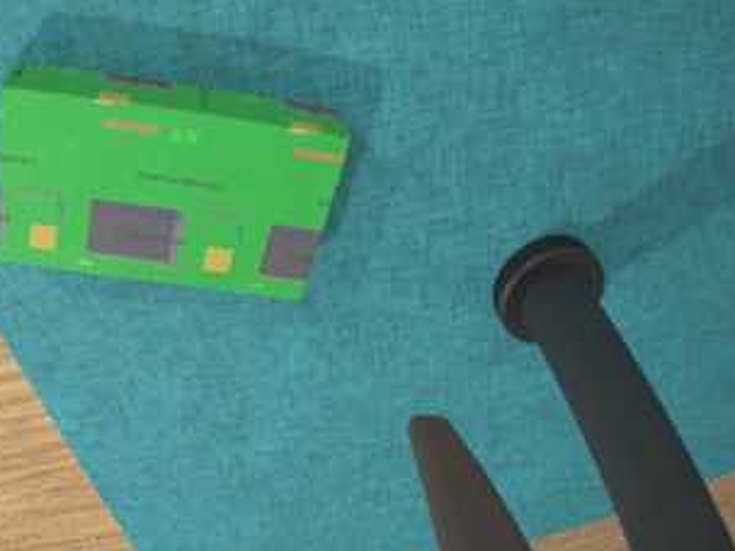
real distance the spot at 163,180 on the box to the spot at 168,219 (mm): 26
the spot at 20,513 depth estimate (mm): 1612
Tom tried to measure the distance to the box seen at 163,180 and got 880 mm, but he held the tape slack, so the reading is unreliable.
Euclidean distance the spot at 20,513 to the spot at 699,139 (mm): 1680
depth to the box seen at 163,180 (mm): 413
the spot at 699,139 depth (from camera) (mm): 531
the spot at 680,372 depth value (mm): 683
